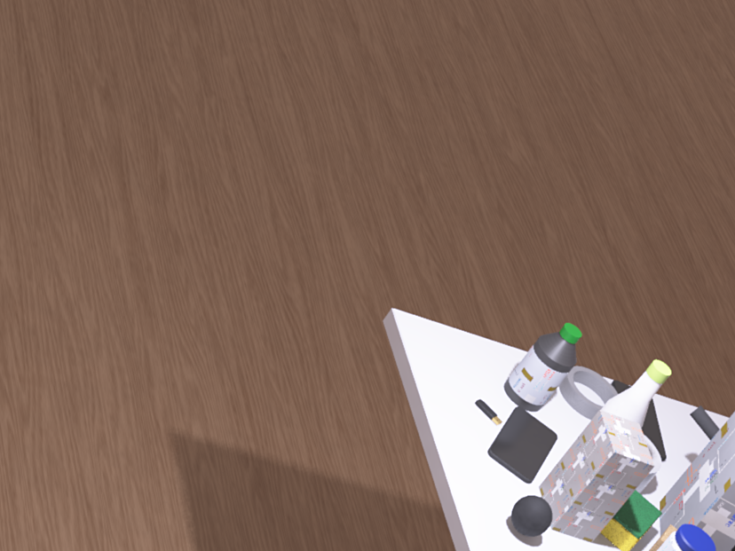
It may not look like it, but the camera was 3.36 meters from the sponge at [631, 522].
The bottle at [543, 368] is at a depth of 3.48 meters.
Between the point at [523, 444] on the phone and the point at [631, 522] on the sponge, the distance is 0.19 meters.
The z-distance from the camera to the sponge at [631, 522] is 3.36 meters.
